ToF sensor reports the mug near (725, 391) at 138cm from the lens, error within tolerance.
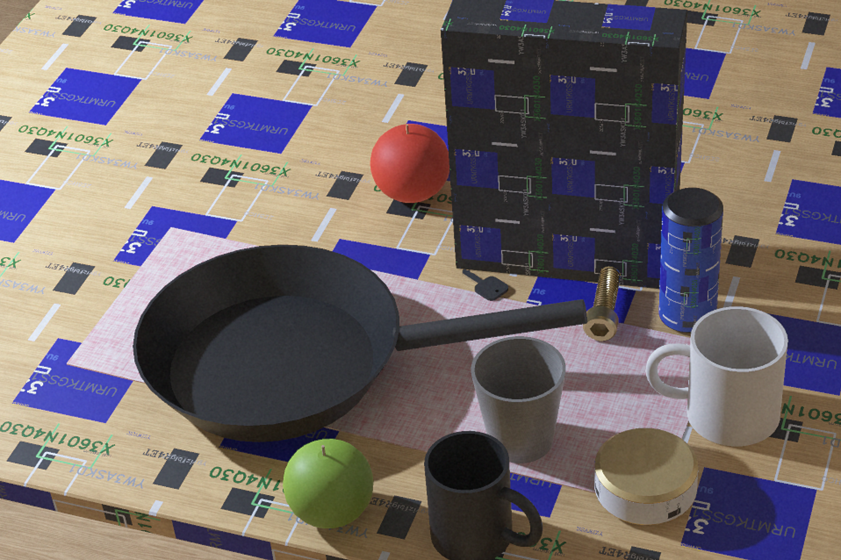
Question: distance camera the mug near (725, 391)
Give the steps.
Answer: Depth ≈ 138.0 cm, as given
No estimate is needed, so the answer is 138.0 cm.
